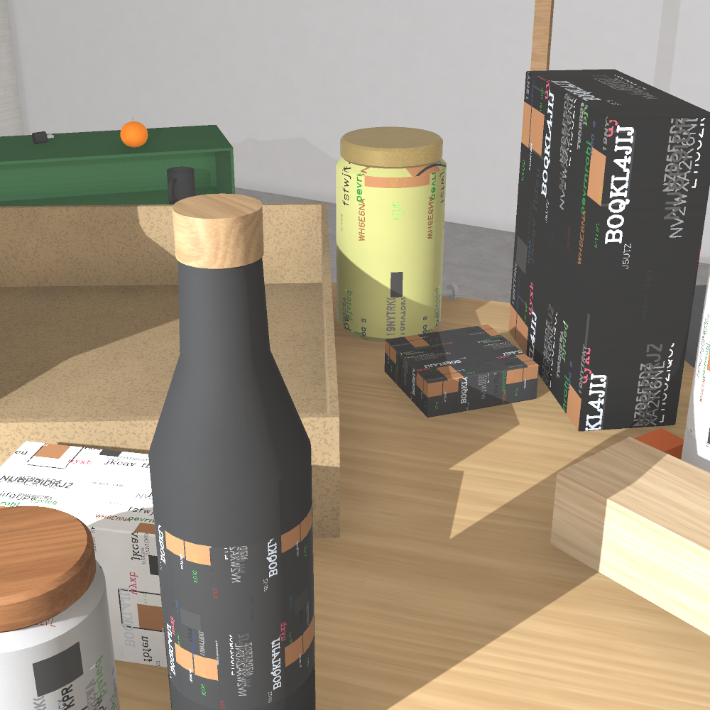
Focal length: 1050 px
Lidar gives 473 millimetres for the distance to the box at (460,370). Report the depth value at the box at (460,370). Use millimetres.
473 millimetres.

